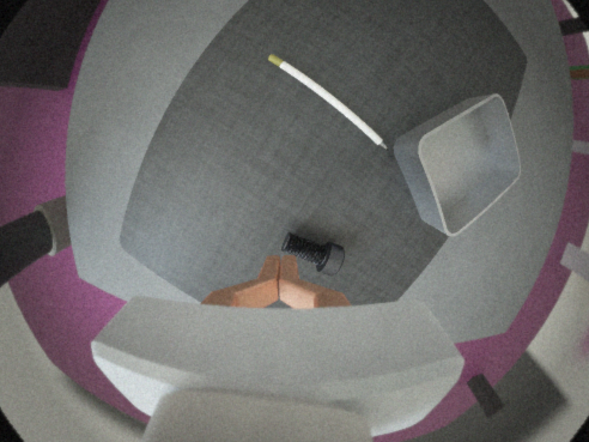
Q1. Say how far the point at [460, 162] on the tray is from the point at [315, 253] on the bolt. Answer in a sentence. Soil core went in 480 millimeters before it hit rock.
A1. Measured in 3D, the distance from the point at [460, 162] on the tray to the point at [315, 253] on the bolt is 193 millimeters.

